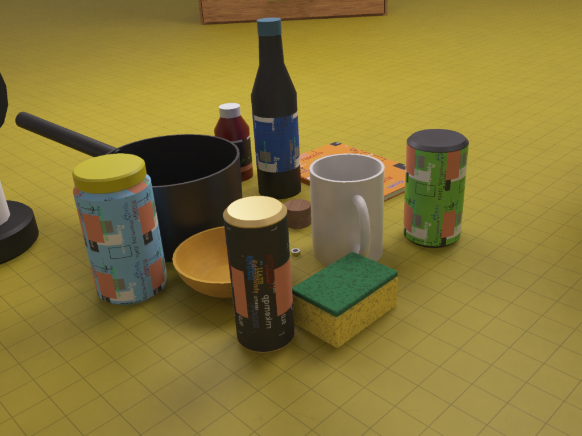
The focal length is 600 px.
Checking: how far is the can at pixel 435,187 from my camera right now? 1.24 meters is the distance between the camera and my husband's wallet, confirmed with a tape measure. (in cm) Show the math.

Actual size: about 13.2 cm
Opposite edges: (433, 247), (438, 129)
Size in pixels = sqrt((438 - 433)^2 + (247 - 129)^2) = 118 px
Distance from the camera = focal length * actual size / size in pixels = 600 * 13.2 / 118 = 67.1 cm
